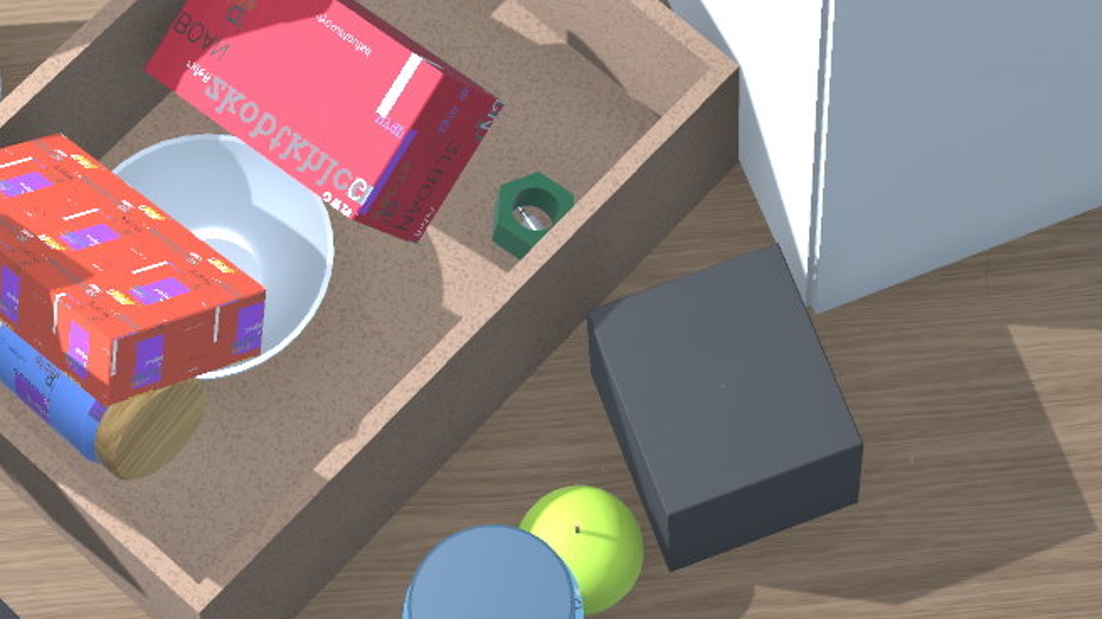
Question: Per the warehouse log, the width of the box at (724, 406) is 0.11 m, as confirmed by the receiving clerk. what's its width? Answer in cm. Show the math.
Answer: Actual span ≈ 11.0 cm (from the question)
There's nothing to calculate: the width is 11.0 cm.
